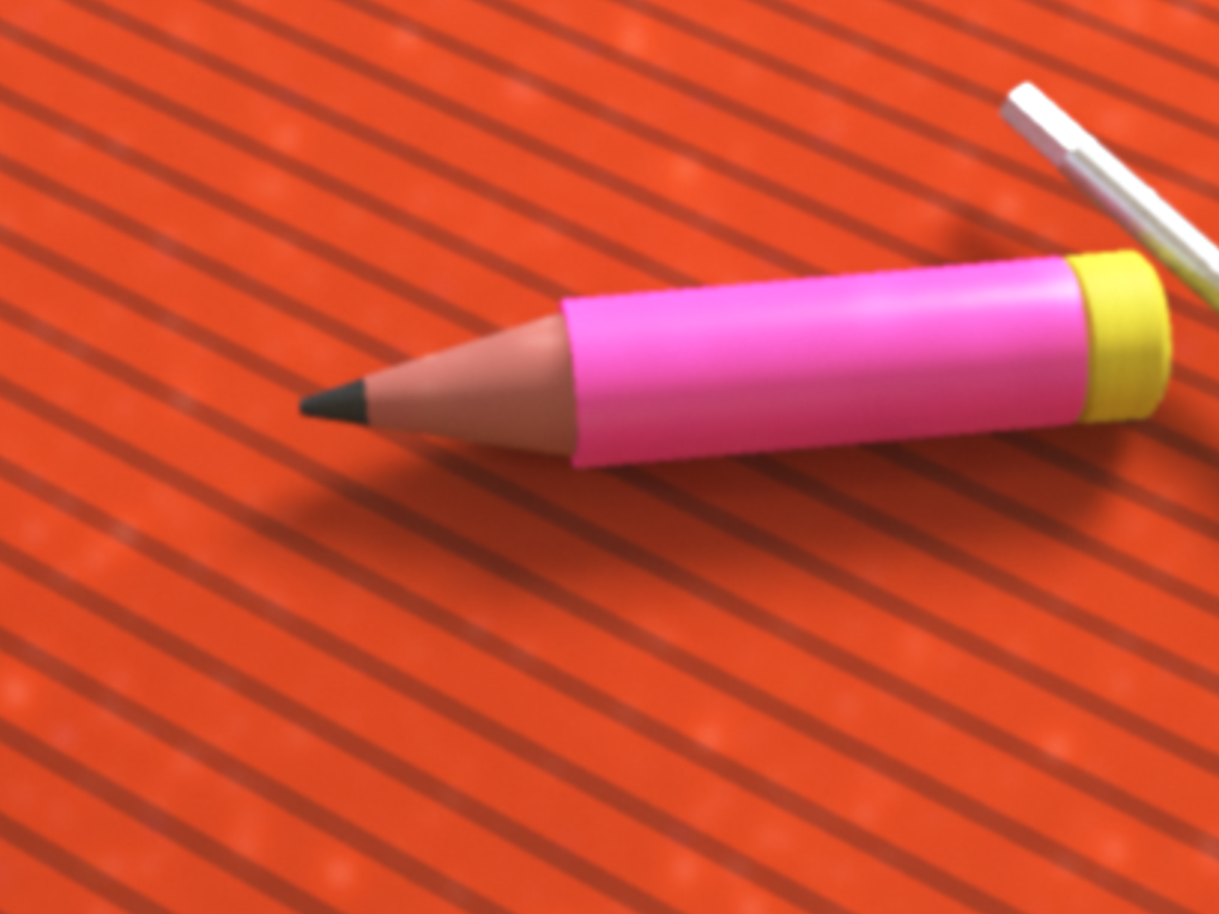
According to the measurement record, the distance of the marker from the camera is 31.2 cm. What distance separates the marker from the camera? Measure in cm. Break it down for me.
Distance from the camera = 31.2 cm (as stated)
There's nothing to calculate: the depth is 31.2 cm.
